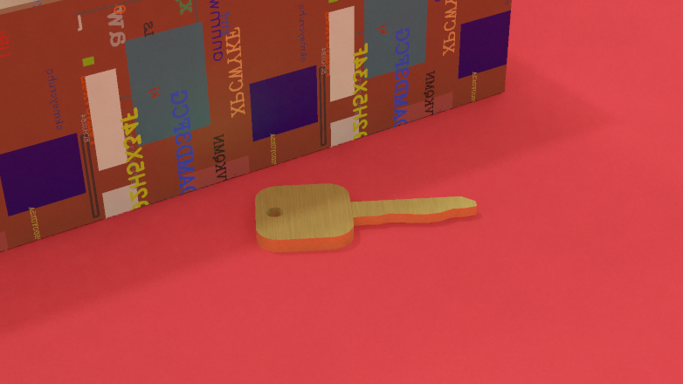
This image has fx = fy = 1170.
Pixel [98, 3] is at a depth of 0.248 m.
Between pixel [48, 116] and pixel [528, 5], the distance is 0.177 m.
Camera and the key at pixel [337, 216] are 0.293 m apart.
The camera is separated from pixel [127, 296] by 0.273 m.
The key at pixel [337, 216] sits 0.293 m from the camera.
